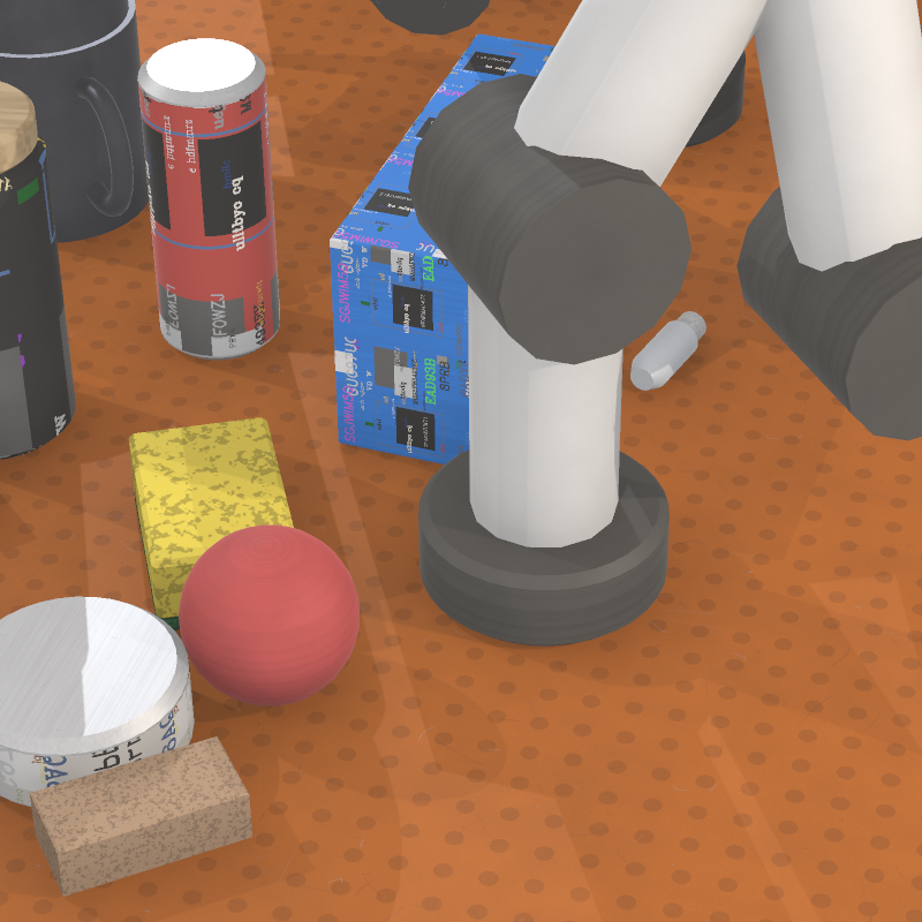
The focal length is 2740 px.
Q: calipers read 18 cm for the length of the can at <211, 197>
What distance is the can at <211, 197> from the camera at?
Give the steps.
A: True size = 18.0 cm, as given
Opposite edges: (199, 39), (220, 358)
Apparent size = sqrt((220 - 199)^2 + (358 - 39)^2) = 320 px
Depth = focal length * true size / apparent size = 2740 * 18.0 / 320 = 154.1 cm
